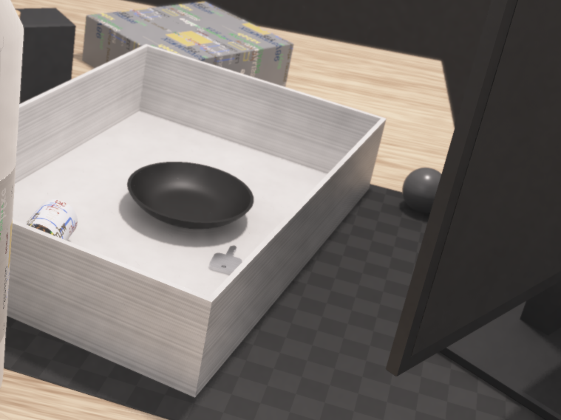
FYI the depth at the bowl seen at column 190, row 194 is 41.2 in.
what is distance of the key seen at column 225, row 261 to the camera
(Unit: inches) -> 37 in.
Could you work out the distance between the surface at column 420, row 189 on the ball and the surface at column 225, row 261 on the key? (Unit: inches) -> 10.7 in.
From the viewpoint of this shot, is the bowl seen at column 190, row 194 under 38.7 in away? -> No.
